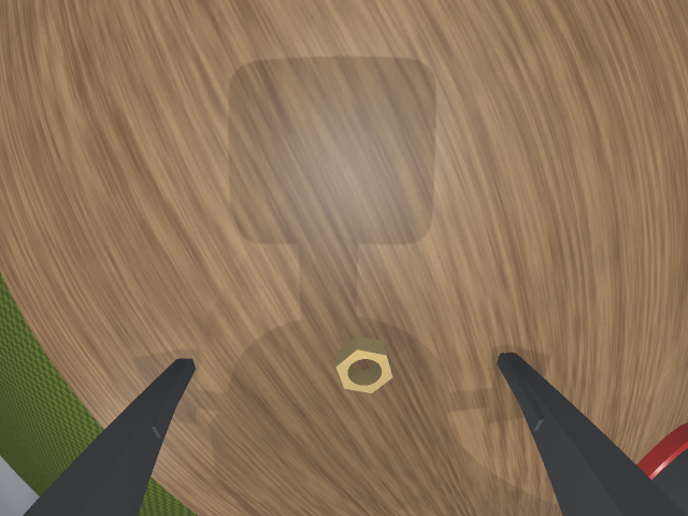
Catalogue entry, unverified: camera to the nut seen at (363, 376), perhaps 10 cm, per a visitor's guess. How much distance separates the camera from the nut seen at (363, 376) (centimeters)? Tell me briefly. 10.4 cm, roughly.
